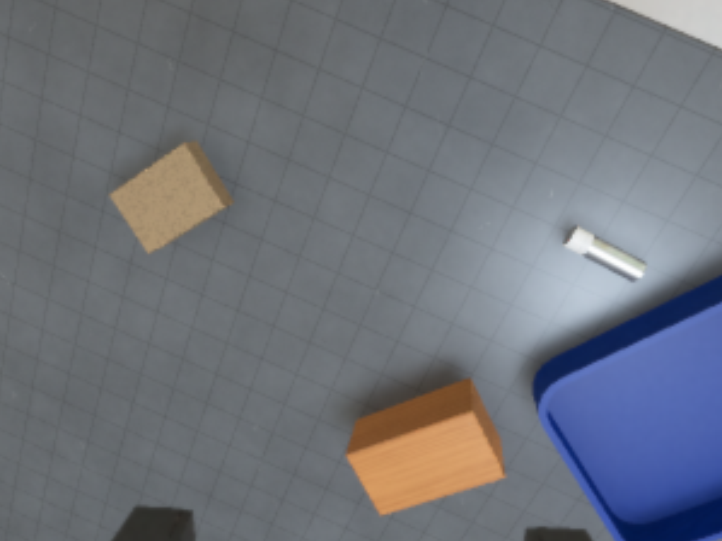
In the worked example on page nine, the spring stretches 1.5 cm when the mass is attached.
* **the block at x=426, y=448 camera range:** 36.9 cm.
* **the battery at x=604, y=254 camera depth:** 35.4 cm.
